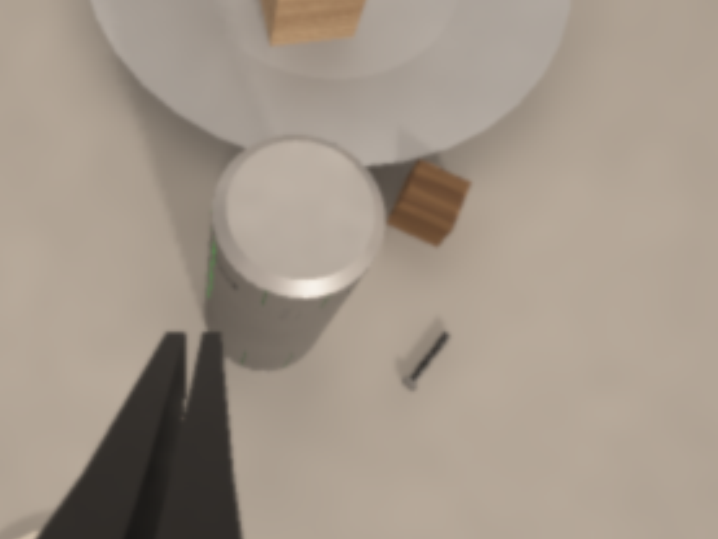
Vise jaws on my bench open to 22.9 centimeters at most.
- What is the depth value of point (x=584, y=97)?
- 44.1 centimeters
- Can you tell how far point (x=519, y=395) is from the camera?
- 38.8 centimeters
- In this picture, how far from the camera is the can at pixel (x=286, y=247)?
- 24.4 centimeters
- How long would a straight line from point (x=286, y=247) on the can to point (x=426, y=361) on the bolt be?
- 15.1 centimeters
